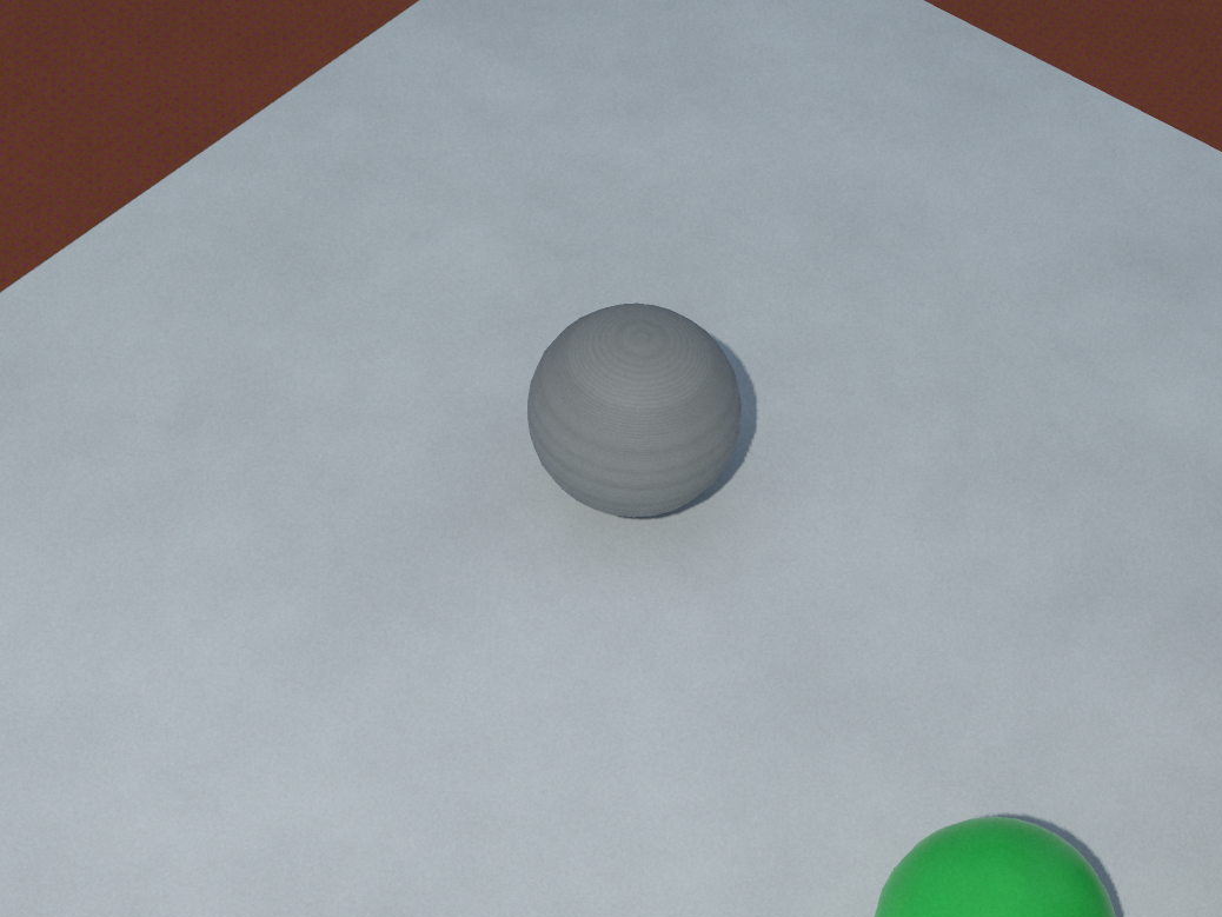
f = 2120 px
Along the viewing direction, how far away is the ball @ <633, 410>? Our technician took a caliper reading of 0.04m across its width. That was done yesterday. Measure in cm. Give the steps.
True span: about 4.0 cm, as given
Endpoints: (528, 410), (741, 410)
Apparent span = 741 - 528 = 213 px
Distance = focal length * true span / apparent span = 2120 * 4.0 / 213 = 39.8 cm
